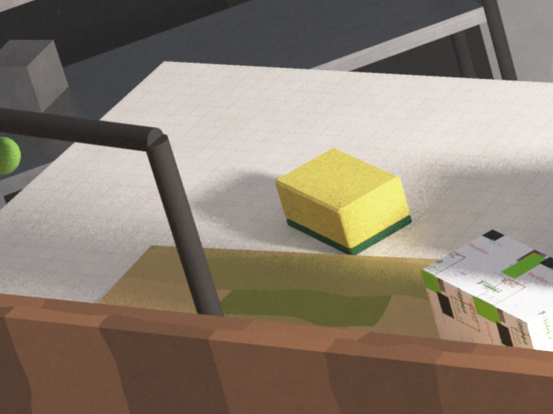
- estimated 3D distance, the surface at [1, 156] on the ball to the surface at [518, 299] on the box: 38 cm.
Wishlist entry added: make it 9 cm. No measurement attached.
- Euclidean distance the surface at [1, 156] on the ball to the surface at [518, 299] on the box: 38 cm.
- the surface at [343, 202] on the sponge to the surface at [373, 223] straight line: 3 cm.
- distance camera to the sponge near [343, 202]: 268 cm.
